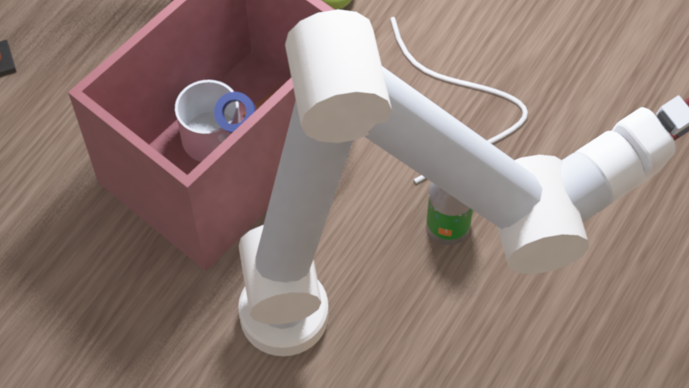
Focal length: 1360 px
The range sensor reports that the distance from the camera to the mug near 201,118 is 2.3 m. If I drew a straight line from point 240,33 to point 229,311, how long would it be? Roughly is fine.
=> Straight line: 0.5 m.
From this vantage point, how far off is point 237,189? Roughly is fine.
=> Depth: 2.1 m.
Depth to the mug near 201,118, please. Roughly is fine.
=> The answer is 2.3 m.
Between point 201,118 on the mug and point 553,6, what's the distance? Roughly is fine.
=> It comes to 0.7 m.
